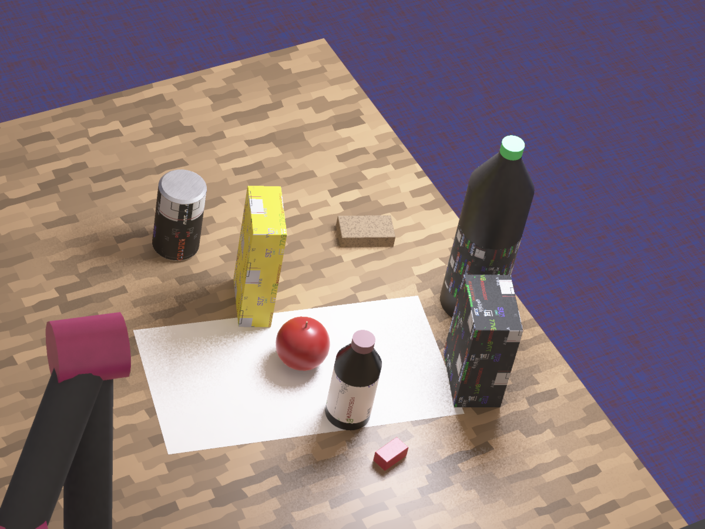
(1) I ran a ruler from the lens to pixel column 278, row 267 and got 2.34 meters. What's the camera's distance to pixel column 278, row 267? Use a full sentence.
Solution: The distance from the camera to pixel column 278, row 267 is 2.34 meters.
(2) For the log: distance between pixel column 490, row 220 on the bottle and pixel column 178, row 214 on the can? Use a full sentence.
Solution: Measured point to point, pixel column 490, row 220 on the bottle and pixel column 178, row 214 on the can are 0.34 meters apart.
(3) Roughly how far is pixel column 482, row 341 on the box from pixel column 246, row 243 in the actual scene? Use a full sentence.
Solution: From pixel column 482, row 341 on the box to pixel column 246, row 243 it is 0.27 meters.
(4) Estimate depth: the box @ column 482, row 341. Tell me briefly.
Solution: The box @ column 482, row 341 sits 2.29 meters from the camera.
